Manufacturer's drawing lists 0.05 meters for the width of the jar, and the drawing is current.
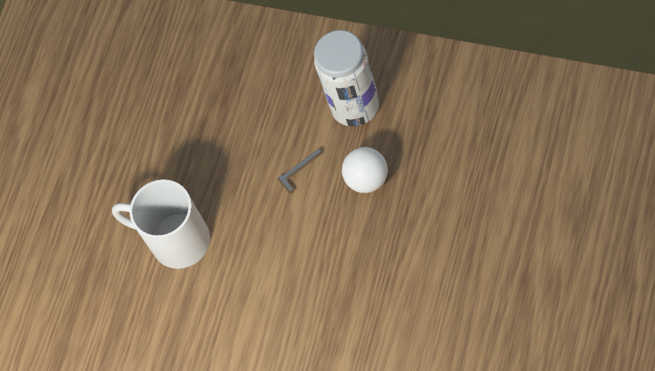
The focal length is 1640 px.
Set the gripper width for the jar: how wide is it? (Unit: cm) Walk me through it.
True span ~ 5.0 cm (given)
There's nothing to calculate: the width is 5.0 cm.
